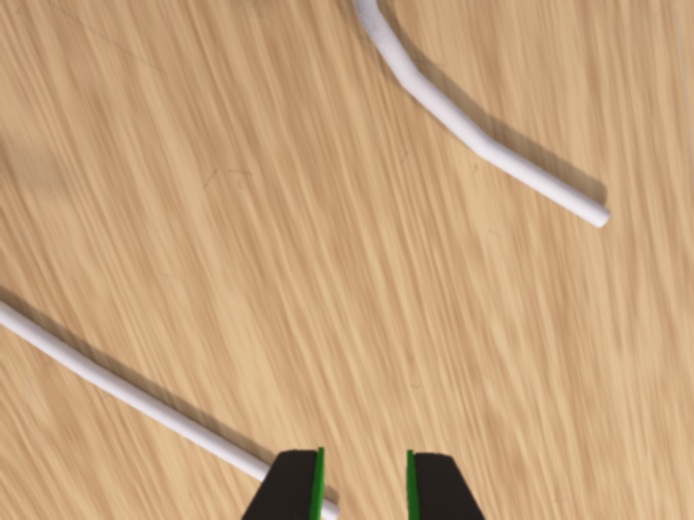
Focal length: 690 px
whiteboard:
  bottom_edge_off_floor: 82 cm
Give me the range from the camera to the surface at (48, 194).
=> Roughly 15.4 cm.
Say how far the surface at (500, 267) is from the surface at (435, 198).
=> About 2.2 cm.
